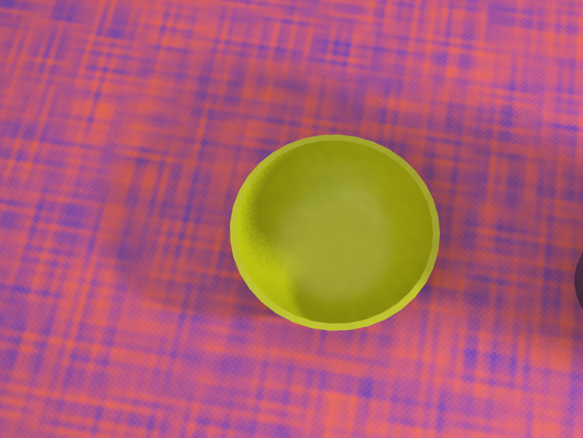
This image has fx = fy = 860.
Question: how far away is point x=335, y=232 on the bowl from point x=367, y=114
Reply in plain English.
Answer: As the crow flies, point x=335, y=232 on the bowl to point x=367, y=114 is 0.068m.

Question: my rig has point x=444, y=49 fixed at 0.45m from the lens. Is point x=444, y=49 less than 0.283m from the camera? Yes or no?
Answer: No

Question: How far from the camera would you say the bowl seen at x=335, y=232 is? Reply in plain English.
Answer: Seen from the camera, the bowl seen at x=335, y=232 lies at a depth of 0.408m.

